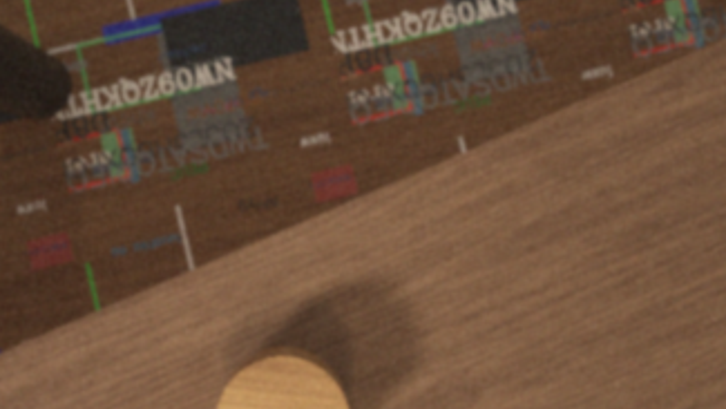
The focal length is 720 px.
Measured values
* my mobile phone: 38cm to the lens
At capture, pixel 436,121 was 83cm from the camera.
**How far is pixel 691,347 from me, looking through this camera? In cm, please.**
27.9 cm

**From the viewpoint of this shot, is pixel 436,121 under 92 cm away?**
yes

